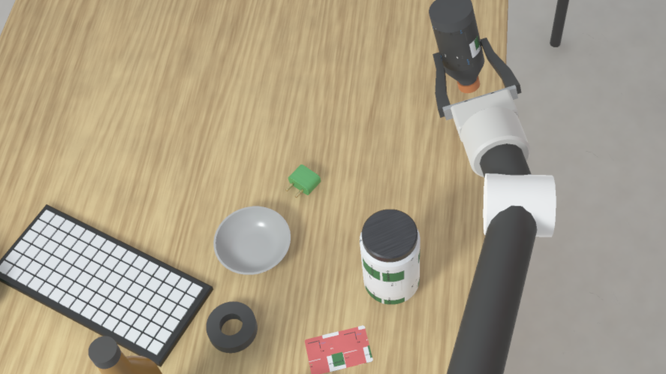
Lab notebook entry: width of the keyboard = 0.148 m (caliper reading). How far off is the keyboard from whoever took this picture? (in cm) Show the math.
Physical size ≈ 14.8 cm (as stated)
Opposite edges: (79, 323), (122, 242)
Size in pixels = √((122 - 79)² + (323 - 242)²) = 92 px
Focal length ≈ 940 px
Distance from the camera = focal length × physical size / size in pixels = 940 × 14.8 / 92 = 151.2 cm
